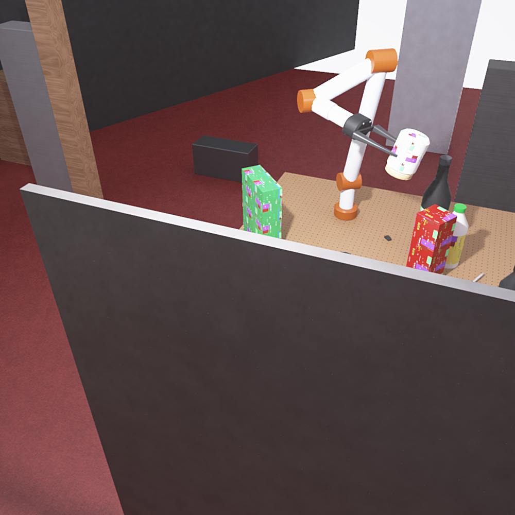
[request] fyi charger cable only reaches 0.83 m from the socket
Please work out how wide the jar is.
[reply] Looks like 0.07 m.
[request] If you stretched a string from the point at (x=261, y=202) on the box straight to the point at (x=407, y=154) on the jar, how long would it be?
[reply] Estimated: 0.41 m.
